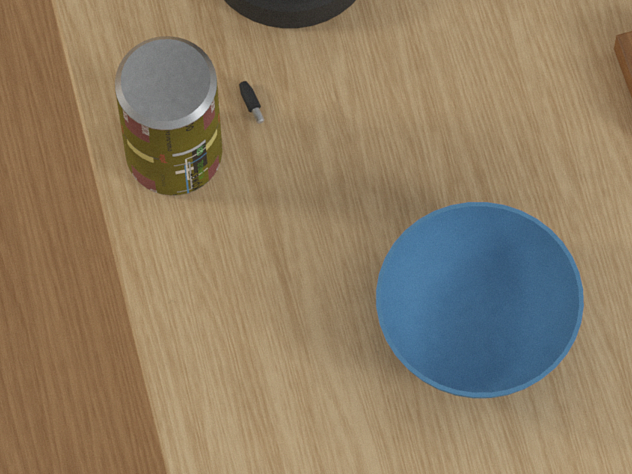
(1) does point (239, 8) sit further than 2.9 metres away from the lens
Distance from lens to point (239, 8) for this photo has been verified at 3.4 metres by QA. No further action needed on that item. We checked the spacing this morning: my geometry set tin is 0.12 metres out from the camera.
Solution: yes
